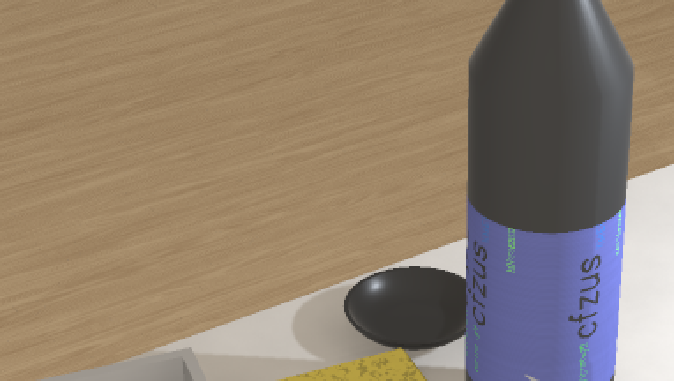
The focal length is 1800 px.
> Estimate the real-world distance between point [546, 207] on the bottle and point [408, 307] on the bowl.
24 centimeters
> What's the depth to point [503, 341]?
100 centimeters
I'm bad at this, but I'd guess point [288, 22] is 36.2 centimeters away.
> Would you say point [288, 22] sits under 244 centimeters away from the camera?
no
